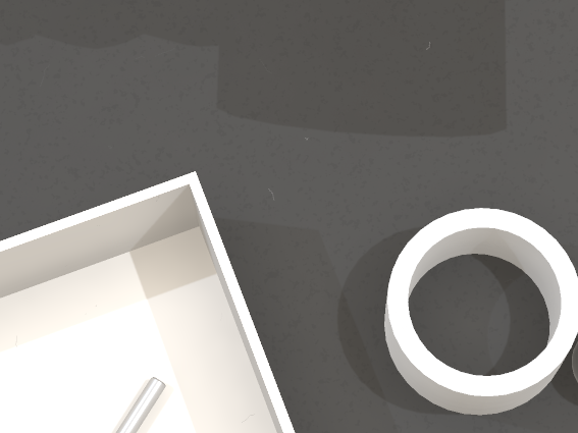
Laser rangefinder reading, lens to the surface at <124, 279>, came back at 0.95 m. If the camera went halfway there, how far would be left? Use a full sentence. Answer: That comes to 0.475 m.
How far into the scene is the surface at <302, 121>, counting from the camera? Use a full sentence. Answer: Relative to the camera, the surface at <302, 121> sits at a depth of 0.977 m.
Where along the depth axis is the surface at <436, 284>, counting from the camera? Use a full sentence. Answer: The distance between the lens and the surface at <436, 284> is 0.949 m.
